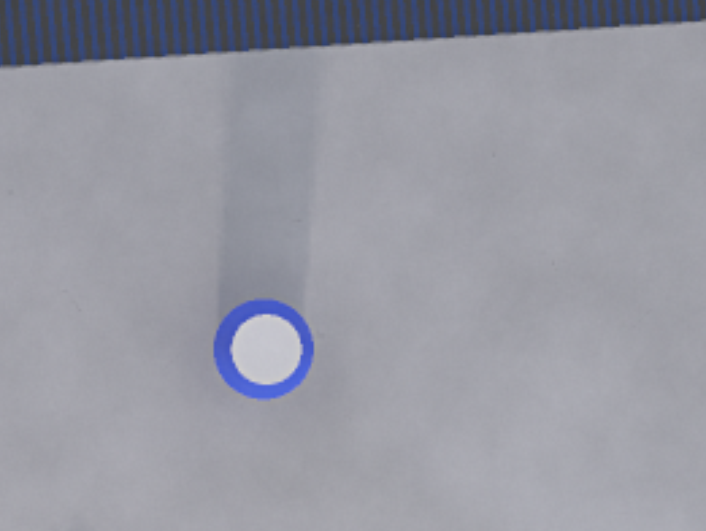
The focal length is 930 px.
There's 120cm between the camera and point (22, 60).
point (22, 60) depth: 120cm.
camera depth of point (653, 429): 53.7cm.
